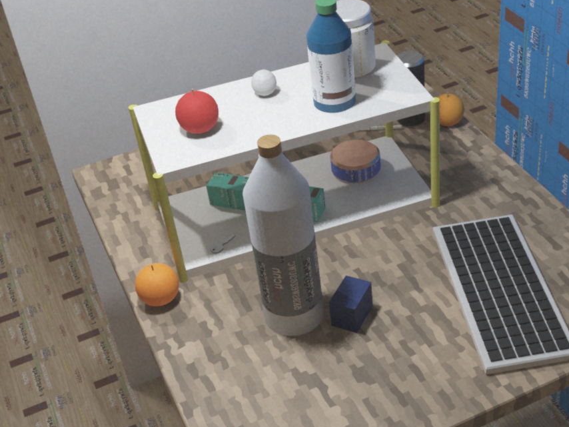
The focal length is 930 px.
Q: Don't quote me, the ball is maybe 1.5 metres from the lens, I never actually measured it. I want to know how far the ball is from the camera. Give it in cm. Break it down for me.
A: Real span ~ 3.8 cm
Edge pixels: (251, 82), (276, 82)
Span in pixels = 276 - 251 = 25 px
Distance from the camera = focal length * real span / span in pixels = 930 * 3.8 / 25 = 141.4 cm
